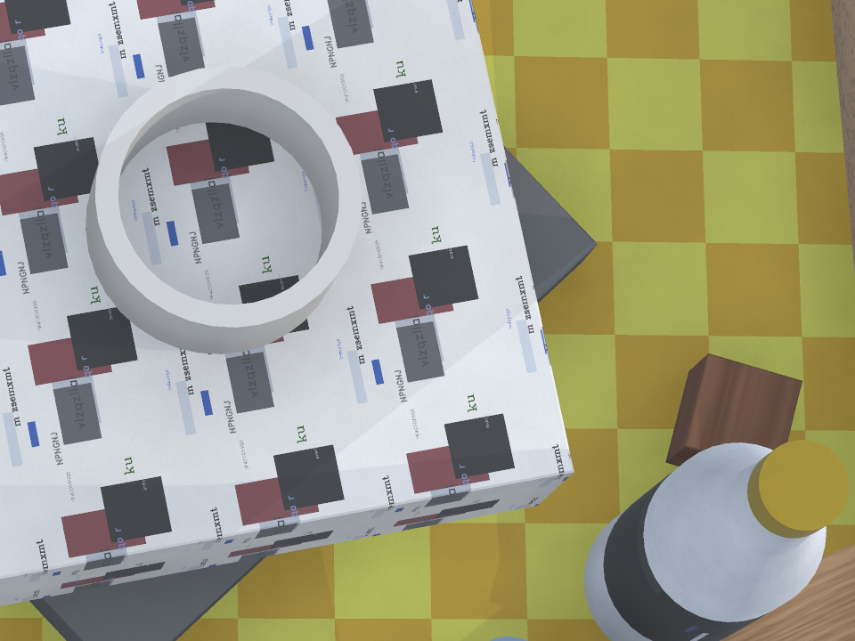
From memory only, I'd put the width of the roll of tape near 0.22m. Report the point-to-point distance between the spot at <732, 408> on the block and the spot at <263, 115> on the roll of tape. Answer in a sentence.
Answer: Between the spot at <732, 408> on the block and the spot at <263, 115> on the roll of tape, the distance is 0.23m.
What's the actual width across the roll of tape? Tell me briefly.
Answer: Measured across, the roll of tape comes to 0.09m.
